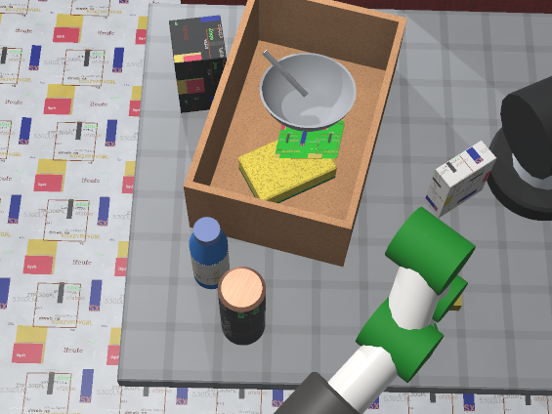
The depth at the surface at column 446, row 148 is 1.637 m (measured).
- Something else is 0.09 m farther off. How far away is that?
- 1.727 m
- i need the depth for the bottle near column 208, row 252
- 1.416 m
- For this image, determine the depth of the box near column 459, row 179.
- 1.49 m
